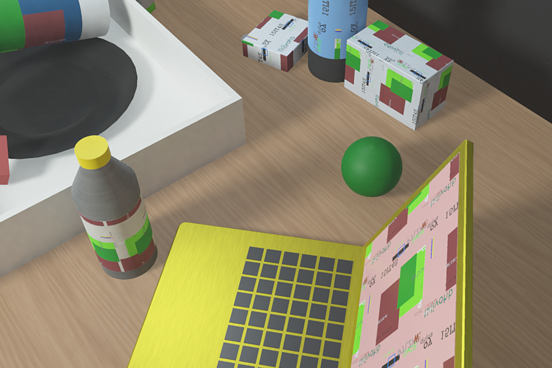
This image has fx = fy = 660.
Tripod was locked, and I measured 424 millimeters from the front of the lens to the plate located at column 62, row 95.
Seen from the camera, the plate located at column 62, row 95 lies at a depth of 424 millimeters.
